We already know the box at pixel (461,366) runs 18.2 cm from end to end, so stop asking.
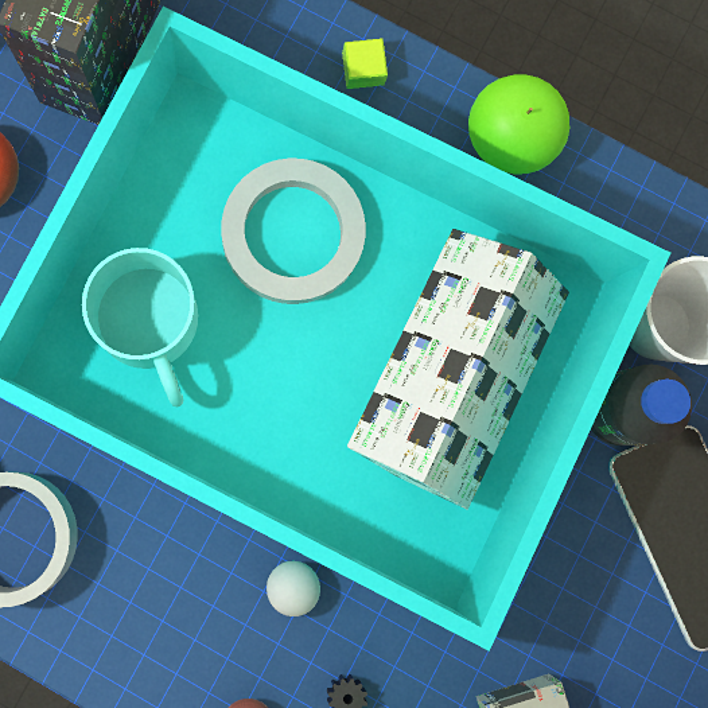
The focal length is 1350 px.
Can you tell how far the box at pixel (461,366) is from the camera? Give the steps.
Real size = 18.2 cm (as stated)
Endpoints: (406, 479), (515, 248)
Apparent size = √((515 - 406)² + (479 - 248)²) = 255 px
Depth = focal length · real size / apparent size = 1350 · 18.2 / 255 = 96.4 cm
